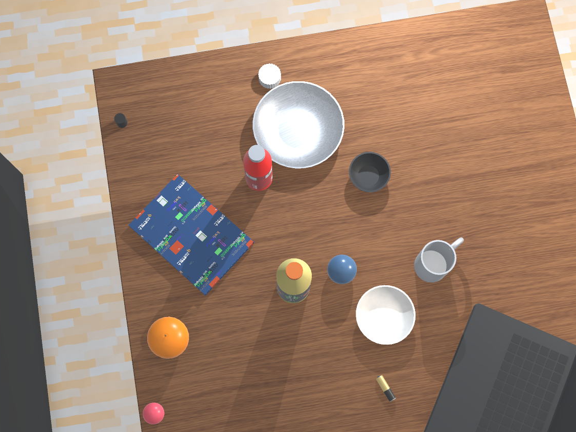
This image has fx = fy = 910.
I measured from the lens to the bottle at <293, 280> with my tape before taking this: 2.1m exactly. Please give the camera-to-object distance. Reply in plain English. That's 2.1m.
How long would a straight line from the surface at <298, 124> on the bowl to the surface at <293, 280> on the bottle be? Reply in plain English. Straight line: 0.5m.
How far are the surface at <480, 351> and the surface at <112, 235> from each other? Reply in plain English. 1.47m
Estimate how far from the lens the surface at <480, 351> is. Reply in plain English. It's 2.27m away.
